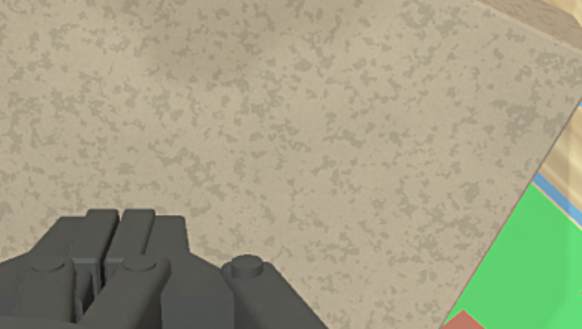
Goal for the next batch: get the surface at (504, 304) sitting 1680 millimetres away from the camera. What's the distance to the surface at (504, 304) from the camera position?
255 millimetres
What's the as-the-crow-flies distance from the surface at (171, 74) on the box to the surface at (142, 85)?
7 millimetres
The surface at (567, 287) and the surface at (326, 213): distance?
84 millimetres
